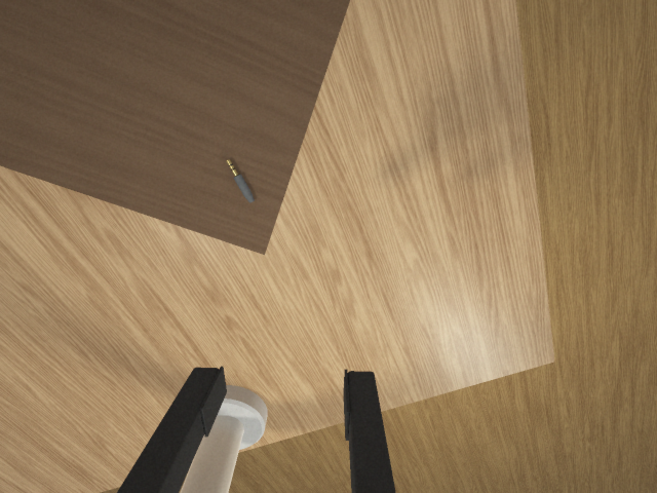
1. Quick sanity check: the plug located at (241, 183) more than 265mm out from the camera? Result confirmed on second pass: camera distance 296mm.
yes
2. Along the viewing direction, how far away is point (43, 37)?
roughly 251mm
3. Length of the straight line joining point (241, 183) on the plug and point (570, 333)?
roughly 2229mm
